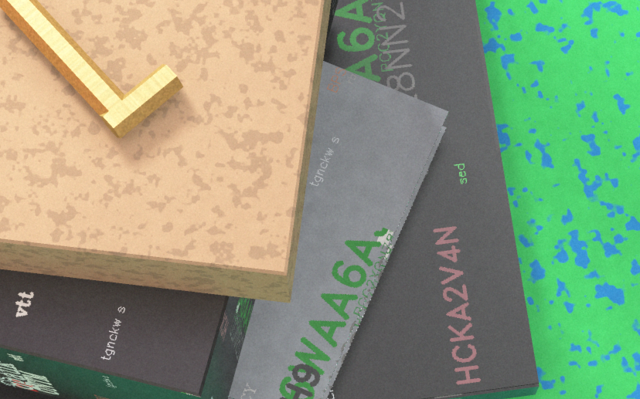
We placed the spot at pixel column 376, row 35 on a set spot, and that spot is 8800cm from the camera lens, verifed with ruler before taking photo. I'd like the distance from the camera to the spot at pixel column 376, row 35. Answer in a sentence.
That 8800cm doesn't fit this picture. I'd estimate 65.1cm.
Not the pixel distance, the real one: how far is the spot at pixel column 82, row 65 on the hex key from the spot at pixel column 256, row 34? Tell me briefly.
Straight line: 4.9cm.
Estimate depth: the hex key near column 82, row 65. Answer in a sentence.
Its depth is about 51.5cm.
